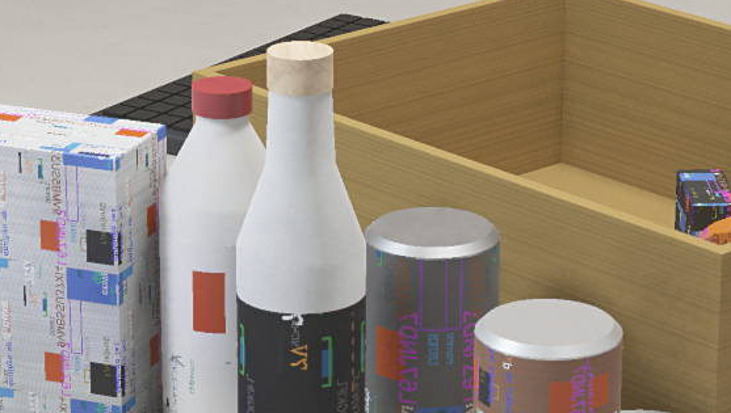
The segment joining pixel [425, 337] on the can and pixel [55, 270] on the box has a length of 0.2 m.
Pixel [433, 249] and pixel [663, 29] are 0.4 m apart.
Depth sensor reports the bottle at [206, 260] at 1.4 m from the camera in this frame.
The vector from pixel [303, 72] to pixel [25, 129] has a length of 0.2 m.
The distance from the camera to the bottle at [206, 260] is 1.4 m.
